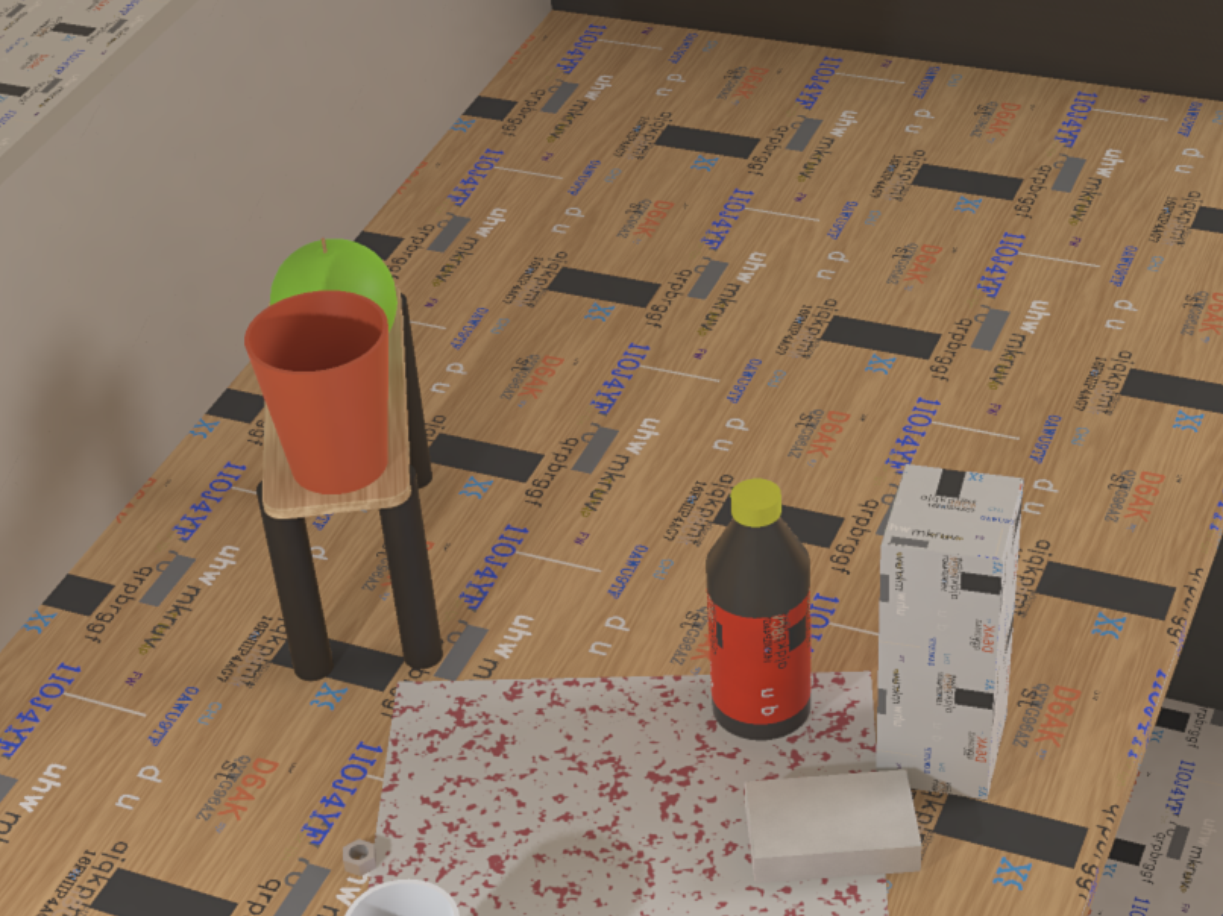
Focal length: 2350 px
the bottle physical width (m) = 0.06
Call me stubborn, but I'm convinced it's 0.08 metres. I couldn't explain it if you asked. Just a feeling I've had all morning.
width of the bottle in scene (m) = 0.06
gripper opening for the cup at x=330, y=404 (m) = 0.08
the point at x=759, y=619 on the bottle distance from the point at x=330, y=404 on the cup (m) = 0.29
